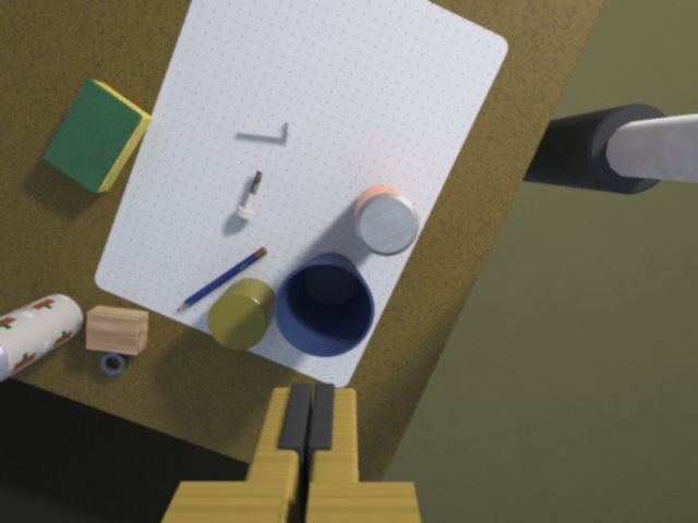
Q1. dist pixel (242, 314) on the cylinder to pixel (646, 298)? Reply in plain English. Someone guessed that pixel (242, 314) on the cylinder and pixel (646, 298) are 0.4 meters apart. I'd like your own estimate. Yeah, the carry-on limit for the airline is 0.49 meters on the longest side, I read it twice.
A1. Roughly 1.431 meters in a straight line.

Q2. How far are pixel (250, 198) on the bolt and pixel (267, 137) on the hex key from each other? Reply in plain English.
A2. 0.066 meters

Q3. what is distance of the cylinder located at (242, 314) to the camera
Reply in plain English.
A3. It's about 0.498 meters away.

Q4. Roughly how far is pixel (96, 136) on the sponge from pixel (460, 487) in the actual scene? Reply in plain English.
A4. 1.57 meters or so.

